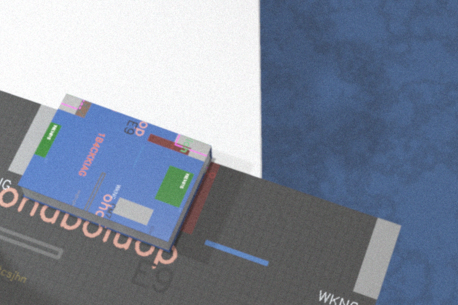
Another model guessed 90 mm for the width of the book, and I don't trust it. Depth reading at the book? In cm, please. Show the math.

Physical span ≈ 12.3 cm
Opposite edges: (94, 224), (135, 118)
Span in pixels = √((135 - 94)² + (224 - 118)²) = 114 px
Focal length ≈ 1110 px
Distance from the camera = focal length · physical span / span in pixels = 1110 · 12.3 / 114 = 119.8 cm
